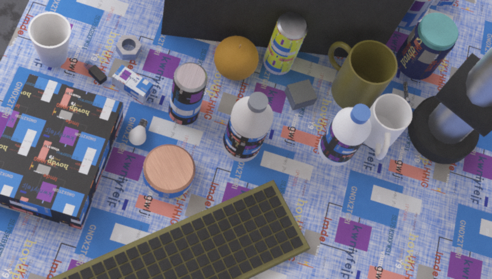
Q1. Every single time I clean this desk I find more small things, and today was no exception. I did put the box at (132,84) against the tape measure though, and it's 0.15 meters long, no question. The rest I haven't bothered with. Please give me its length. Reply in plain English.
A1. I'll go with the given 0.15 meters.

